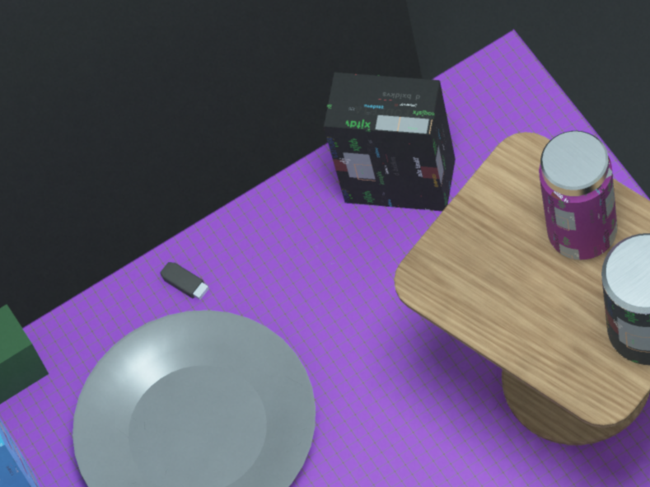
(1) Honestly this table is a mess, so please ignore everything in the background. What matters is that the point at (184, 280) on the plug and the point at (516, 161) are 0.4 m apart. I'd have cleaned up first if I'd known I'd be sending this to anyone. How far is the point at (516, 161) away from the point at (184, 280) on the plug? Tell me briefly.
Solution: 0.4 m
